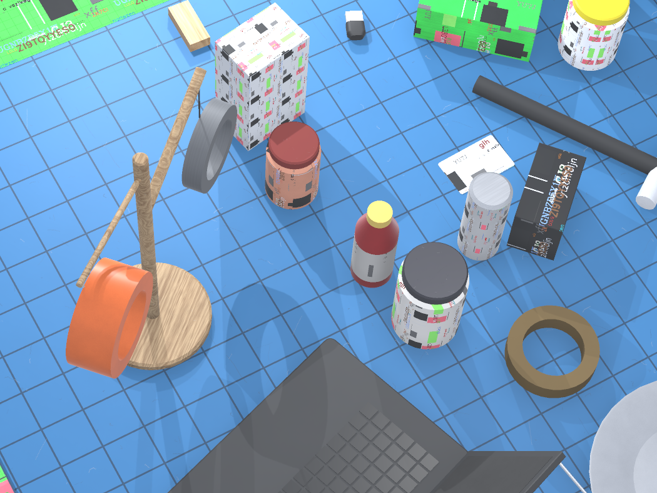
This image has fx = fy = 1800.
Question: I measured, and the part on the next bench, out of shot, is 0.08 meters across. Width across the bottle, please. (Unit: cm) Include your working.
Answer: Distance from the camera ≈ 213.4 cm
Edge pixels: (353, 241), (396, 247)
Size in pixels = √((396 − 353)² + (247 − 241)²) = 43 px
Real size = distance from the camera × size in pixels / focal length = 213.4 × 43 / 1800 = 5.1 cm
